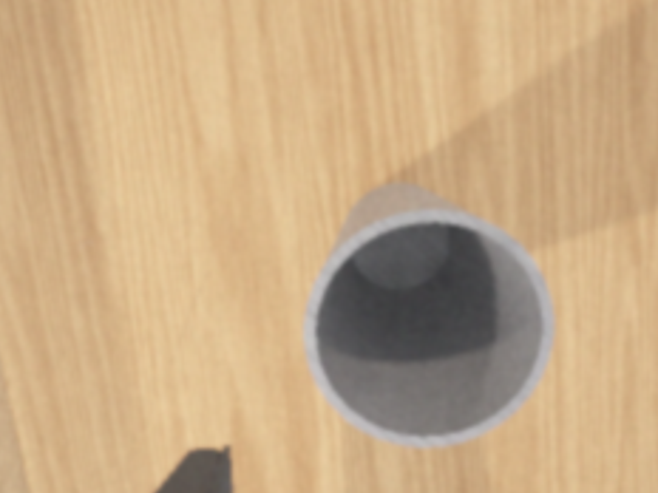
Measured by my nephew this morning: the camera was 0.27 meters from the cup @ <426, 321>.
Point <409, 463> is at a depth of 0.326 meters.
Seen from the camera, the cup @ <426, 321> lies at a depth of 0.27 meters.
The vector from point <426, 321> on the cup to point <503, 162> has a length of 0.073 meters.
